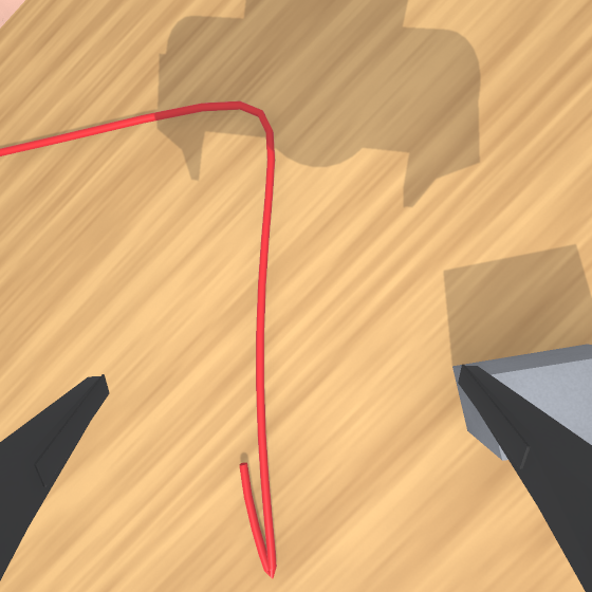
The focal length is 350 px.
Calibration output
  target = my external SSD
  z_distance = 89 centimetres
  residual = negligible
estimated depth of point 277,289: 16.3 centimetres.
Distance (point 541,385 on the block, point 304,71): 16.6 centimetres.
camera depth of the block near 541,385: 11.2 centimetres.
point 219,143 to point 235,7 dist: 7.2 centimetres.
